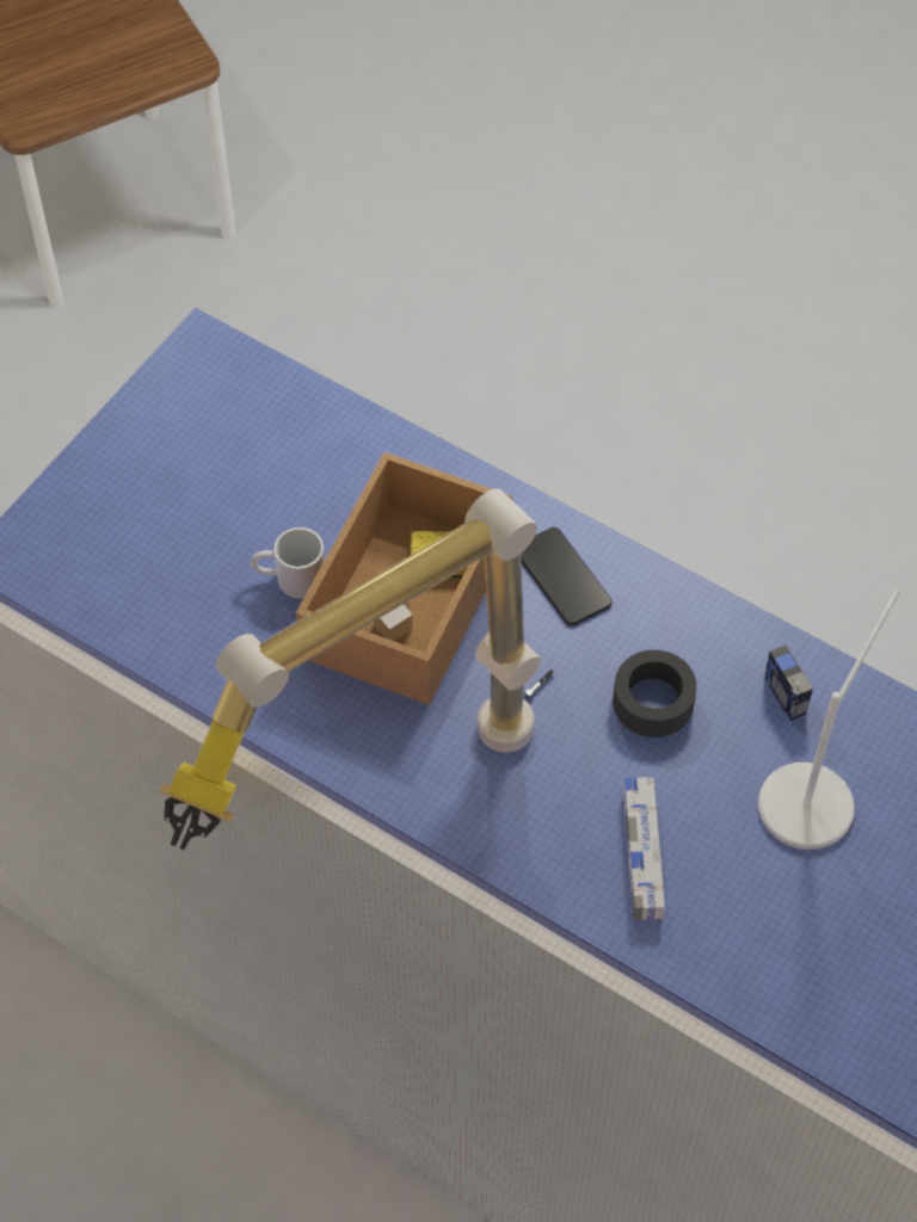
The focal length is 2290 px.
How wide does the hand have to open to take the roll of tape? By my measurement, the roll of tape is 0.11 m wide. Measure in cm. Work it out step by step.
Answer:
Physical span ≈ 11.0 cm (from the question)
Answer: 11.0 cm
